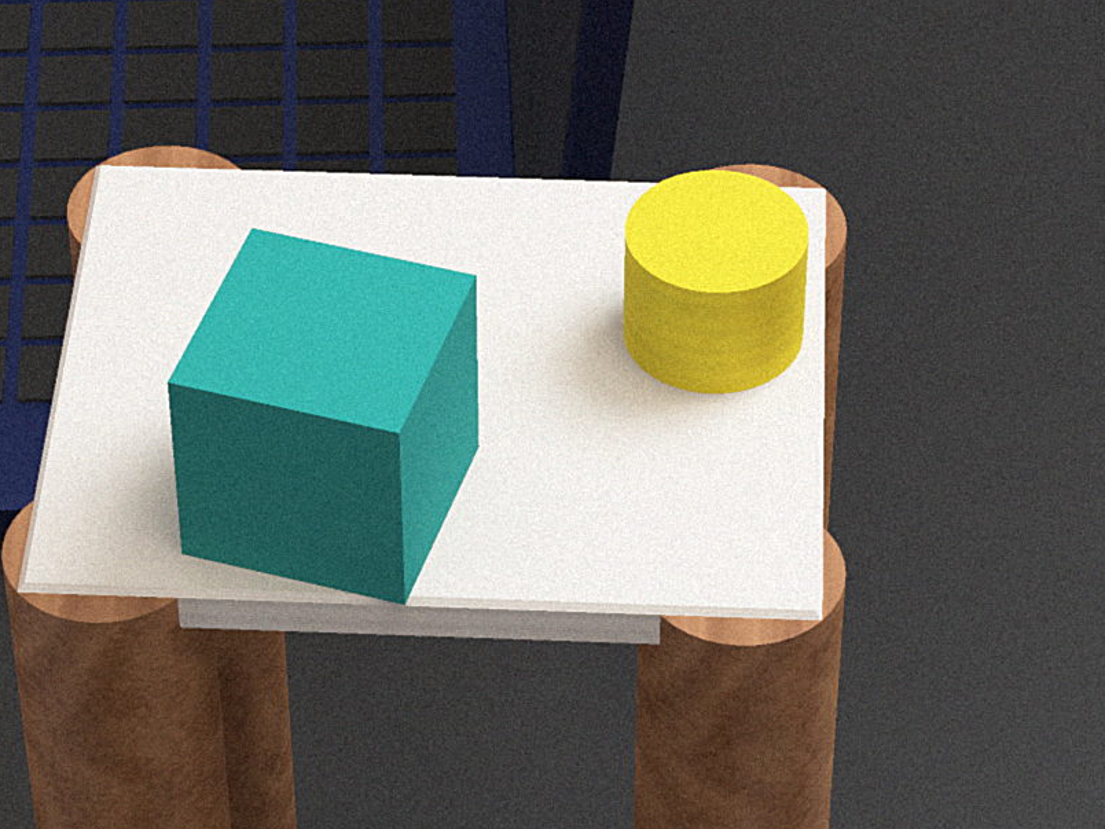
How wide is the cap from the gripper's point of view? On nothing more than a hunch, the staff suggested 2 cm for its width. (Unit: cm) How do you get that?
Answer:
Distance ≈ 64.1 cm
Edges: (625, 280), (806, 283)
Apparent size = √((806 − 625)² + (283 − 280)²) = 181 px
Focal length ≈ 4410 px
Physical size = distance × apparent size ÷ focal length = 64.1 × 181 ÷ 4410 = 2.6 cm
